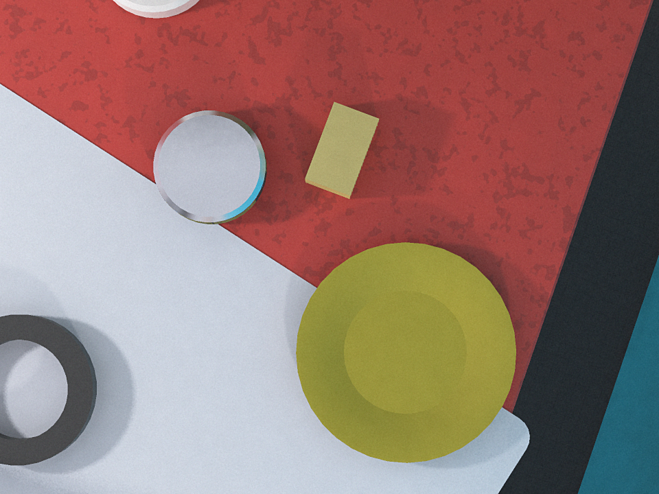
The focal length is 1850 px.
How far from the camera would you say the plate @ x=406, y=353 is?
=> 1.42m
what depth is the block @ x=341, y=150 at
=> 1.39m
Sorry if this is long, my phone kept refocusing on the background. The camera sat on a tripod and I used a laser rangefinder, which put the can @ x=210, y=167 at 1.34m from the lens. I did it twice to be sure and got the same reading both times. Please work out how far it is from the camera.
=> 1.34m
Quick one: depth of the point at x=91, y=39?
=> 1.38m
